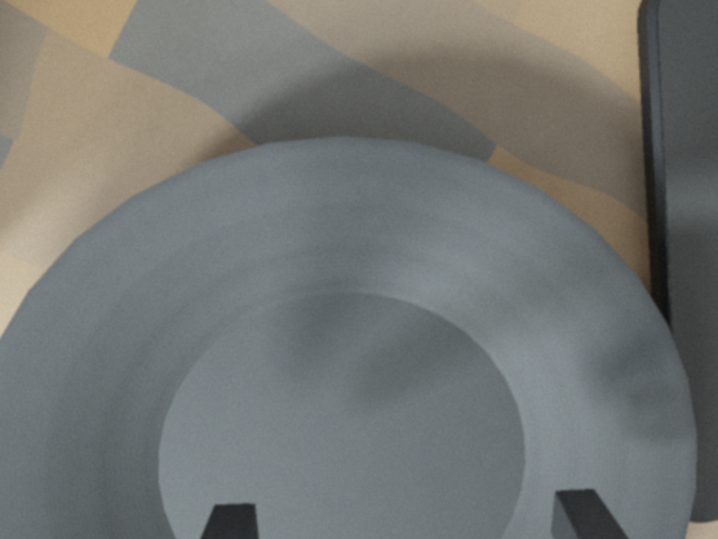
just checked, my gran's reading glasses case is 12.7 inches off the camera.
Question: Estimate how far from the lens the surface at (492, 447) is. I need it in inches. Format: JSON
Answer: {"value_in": 6.7}

